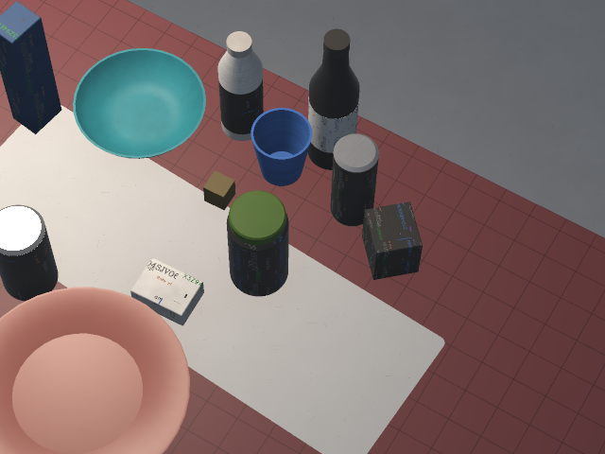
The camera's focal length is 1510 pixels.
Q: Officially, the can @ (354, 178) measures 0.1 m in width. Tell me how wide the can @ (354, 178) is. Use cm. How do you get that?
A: Real size = 10.0 cm (as stated)
No estimate is needed, so the answer is 10.0 cm.
